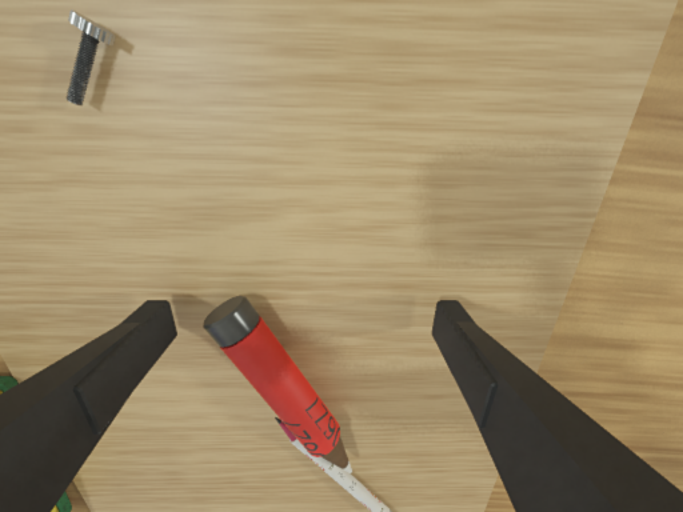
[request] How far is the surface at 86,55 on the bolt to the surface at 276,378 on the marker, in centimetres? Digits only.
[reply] 12
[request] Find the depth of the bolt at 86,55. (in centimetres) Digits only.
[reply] 7.9
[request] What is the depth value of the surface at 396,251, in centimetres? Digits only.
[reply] 11.1
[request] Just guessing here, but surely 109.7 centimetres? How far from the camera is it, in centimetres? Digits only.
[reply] 11.1
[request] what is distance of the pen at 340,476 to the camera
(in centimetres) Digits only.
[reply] 15.5
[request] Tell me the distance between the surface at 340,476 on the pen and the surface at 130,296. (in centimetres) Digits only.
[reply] 14.2
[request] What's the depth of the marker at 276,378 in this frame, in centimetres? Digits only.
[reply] 11.3
